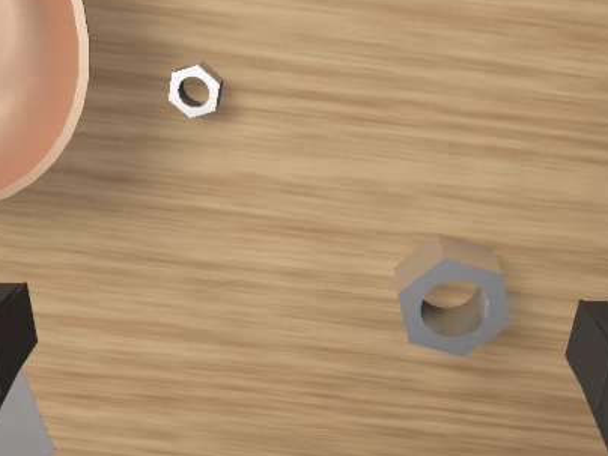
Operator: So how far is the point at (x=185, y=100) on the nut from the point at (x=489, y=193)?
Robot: roughly 0.115 meters
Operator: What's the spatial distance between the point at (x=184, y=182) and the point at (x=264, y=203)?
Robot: roughly 0.031 meters
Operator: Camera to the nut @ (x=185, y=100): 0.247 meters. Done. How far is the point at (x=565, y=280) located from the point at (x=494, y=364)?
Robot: roughly 0.052 meters
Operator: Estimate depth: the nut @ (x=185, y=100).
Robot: 0.247 meters
